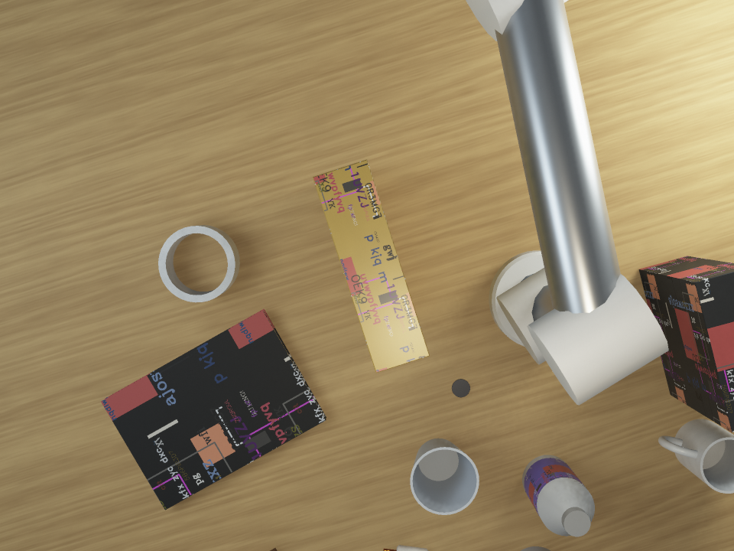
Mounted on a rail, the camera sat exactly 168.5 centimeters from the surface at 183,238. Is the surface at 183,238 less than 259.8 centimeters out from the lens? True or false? true
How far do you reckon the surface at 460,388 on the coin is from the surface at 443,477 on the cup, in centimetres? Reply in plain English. 16.2 centimeters
